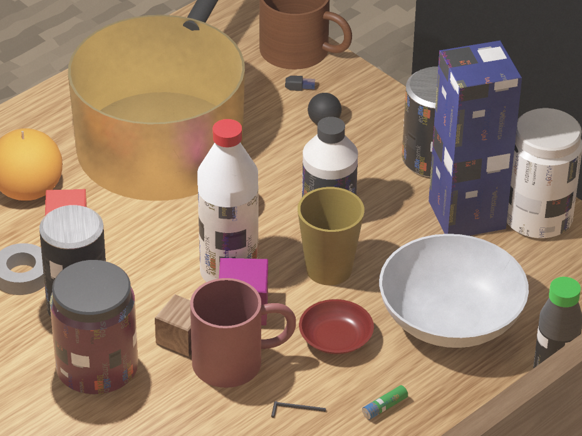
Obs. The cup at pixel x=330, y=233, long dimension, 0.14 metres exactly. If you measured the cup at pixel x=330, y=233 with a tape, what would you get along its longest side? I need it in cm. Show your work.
Physical size ≈ 14.0 cm (given)
No estimate is needed, so the answer is 14.0 cm.
